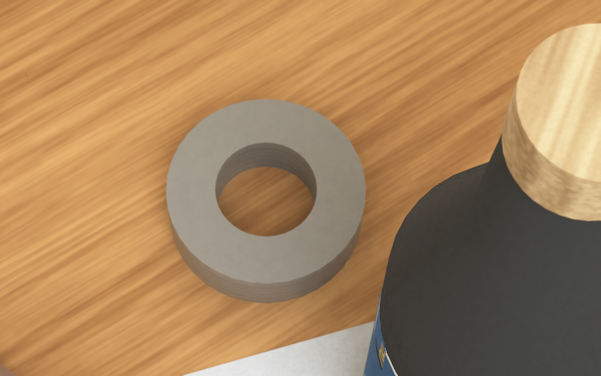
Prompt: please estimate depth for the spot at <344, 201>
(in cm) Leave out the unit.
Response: 48.4

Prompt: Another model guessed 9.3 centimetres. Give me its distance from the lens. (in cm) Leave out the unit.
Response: 48.4

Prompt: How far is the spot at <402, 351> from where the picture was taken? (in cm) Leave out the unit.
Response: 34.7

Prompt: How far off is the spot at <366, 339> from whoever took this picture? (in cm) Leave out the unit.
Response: 48.6

